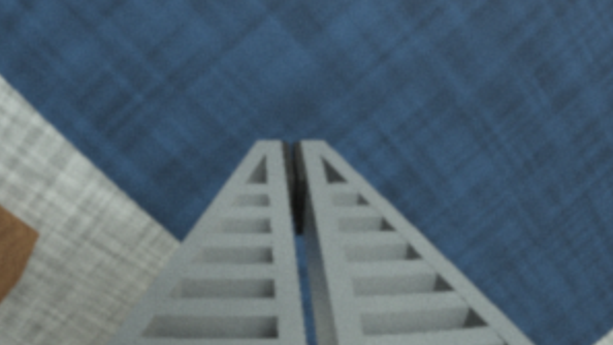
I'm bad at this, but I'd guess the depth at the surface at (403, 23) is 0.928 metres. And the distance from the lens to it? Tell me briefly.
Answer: It's about 0.189 metres away.
